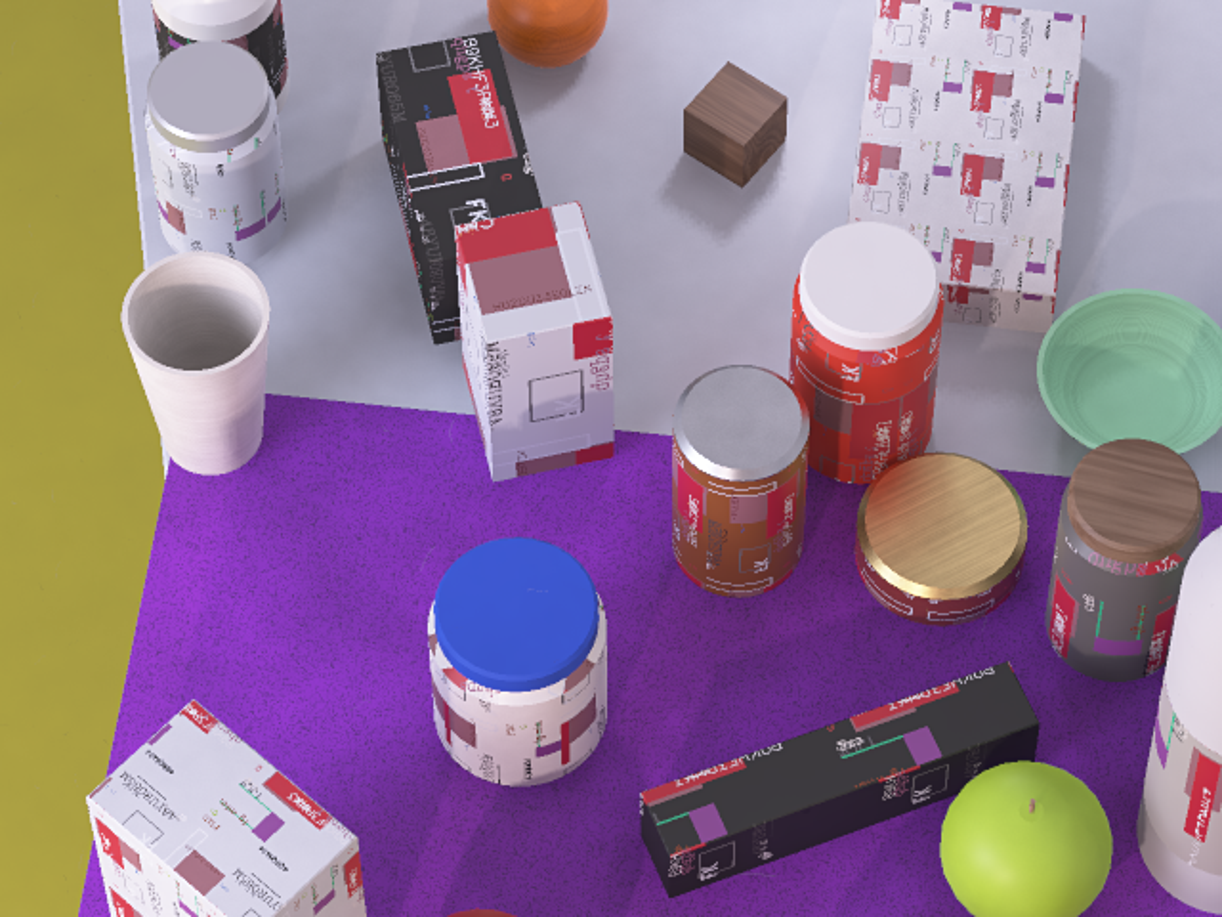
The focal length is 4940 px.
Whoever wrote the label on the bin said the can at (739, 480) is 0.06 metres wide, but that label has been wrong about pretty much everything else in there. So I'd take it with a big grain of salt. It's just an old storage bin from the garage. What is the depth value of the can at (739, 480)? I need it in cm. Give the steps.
Actual size ≈ 6.4 cm
Opposite edges: (673, 481), (804, 481)
Apparent size = 804 − 673 = 131 px
Depth = focal length × actual size / apparent size = 4940 × 6.4 / 131 = 241.3 cm
